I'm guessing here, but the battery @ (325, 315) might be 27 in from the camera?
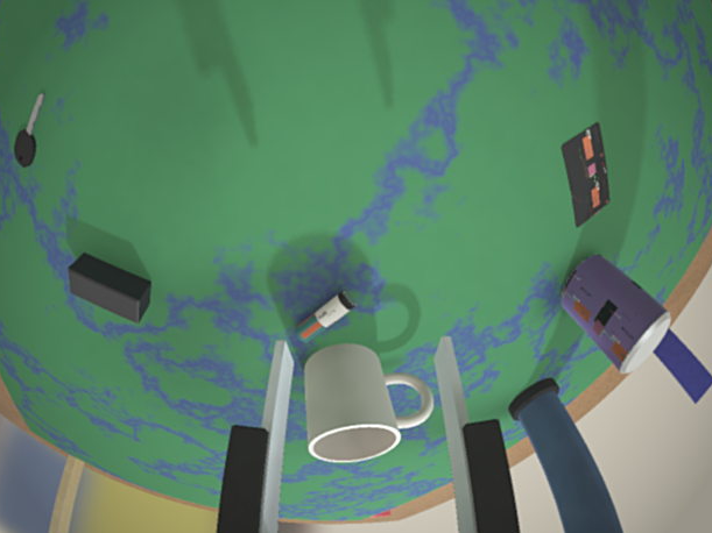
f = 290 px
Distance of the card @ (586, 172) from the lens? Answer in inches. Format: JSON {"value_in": 7.4}
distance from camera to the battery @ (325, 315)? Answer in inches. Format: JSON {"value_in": 8.1}
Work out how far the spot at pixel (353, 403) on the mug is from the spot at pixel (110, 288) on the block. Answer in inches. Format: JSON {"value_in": 7.5}
